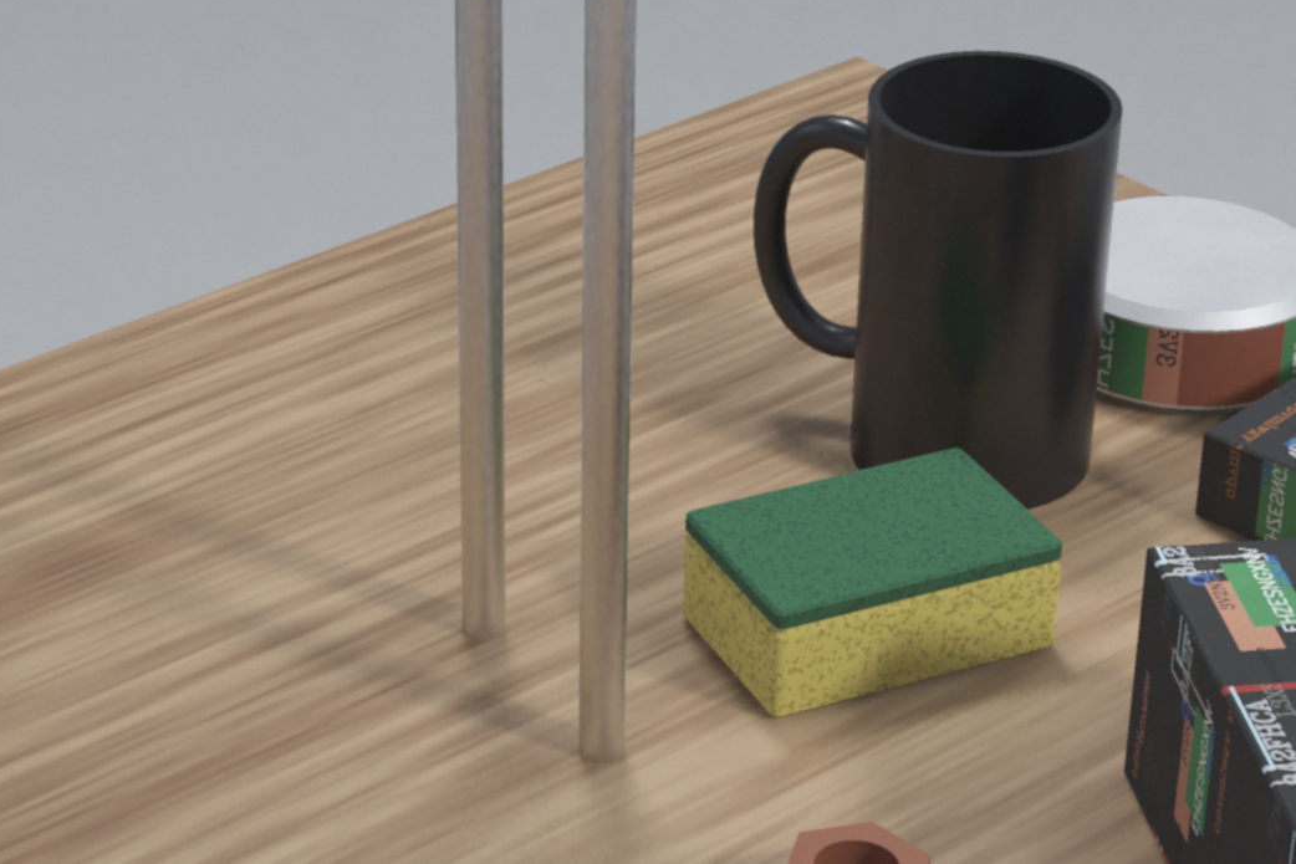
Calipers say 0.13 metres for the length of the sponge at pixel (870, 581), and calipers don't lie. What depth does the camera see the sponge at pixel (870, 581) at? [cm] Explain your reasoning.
Actual size = 13.0 cm (your figure)
Opposite edges: (692, 624), (1057, 537)
Size in the image = √((1057 − 692)² + (624 − 537)²) = 375 px
Focal length ≈ 3450 px
Depth = focal length × actual size ÷ size in the image = 3450 × 13.0 ÷ 375 = 119.6 cm
